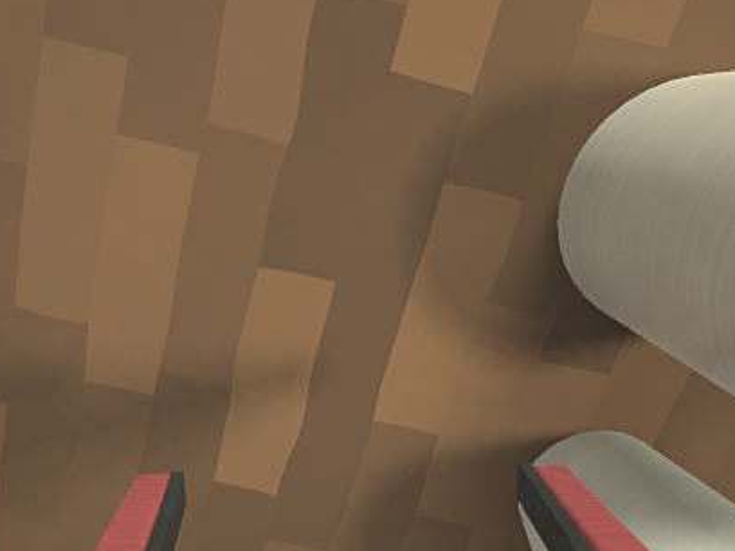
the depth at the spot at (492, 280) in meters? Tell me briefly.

The camera sees the spot at (492, 280) at a depth of 0.201 metres.

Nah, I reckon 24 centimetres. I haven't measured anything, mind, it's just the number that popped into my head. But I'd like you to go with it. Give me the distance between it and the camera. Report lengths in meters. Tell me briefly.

Along the camera's viewing axis, the spot at (492, 280) is 0.201 metres out.

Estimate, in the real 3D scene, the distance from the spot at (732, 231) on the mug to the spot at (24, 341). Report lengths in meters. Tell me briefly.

Straight-line distance, the spot at (732, 231) on the mug to the spot at (24, 341): 0.19 metres.

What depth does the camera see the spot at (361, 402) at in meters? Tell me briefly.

Relative to the camera, the spot at (361, 402) sits at a depth of 0.207 metres.

